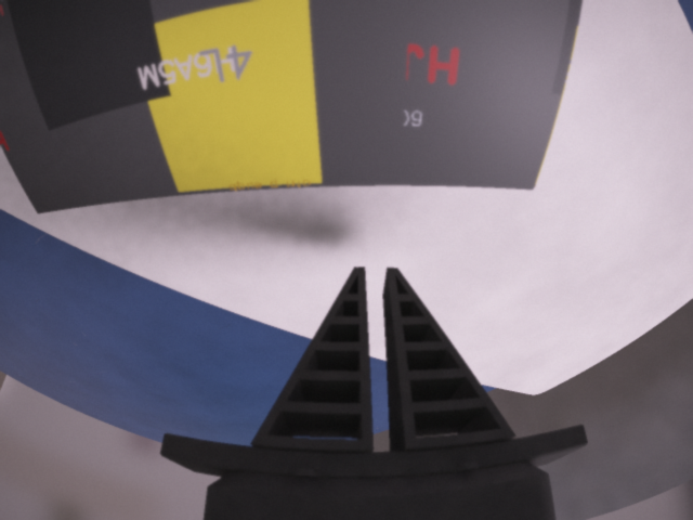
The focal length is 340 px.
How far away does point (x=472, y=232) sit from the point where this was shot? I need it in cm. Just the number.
12
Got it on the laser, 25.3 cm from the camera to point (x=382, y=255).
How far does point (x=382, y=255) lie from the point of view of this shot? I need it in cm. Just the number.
25.3
